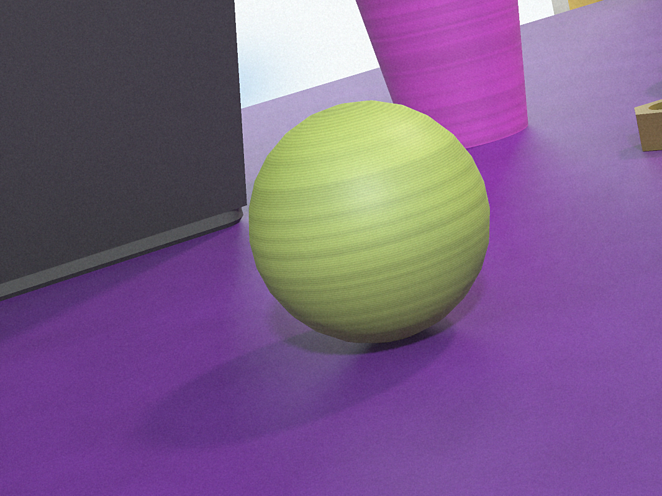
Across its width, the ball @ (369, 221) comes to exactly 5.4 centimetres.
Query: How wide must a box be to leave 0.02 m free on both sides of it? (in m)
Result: 0.094
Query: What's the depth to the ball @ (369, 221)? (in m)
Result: 0.239
